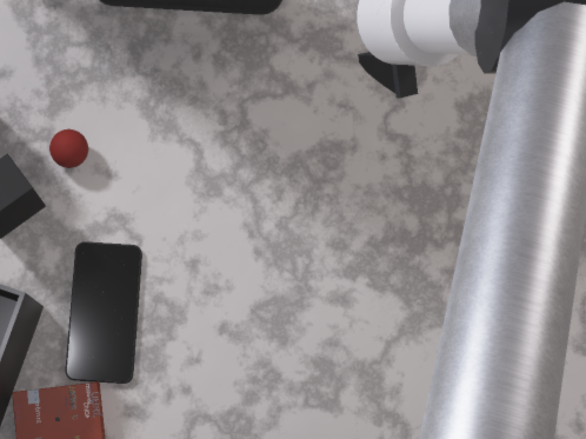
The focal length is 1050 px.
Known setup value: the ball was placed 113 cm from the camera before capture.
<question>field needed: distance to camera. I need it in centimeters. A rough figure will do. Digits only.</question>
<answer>113</answer>
